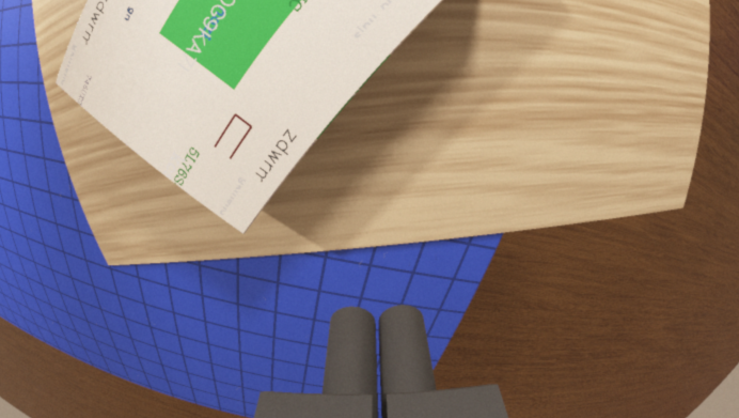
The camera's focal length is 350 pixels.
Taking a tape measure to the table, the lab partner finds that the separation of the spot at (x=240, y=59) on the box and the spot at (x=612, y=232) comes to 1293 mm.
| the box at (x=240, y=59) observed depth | 143 mm |
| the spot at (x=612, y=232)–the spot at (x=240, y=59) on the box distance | 1293 mm |
